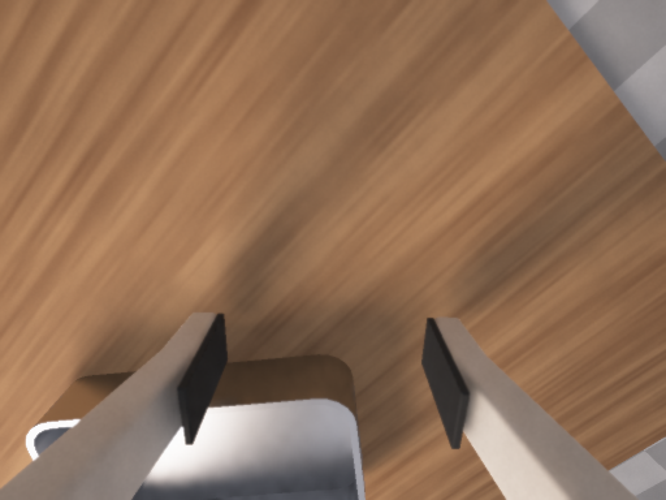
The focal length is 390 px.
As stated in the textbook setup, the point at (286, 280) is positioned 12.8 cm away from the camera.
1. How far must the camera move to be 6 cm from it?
6.8 cm
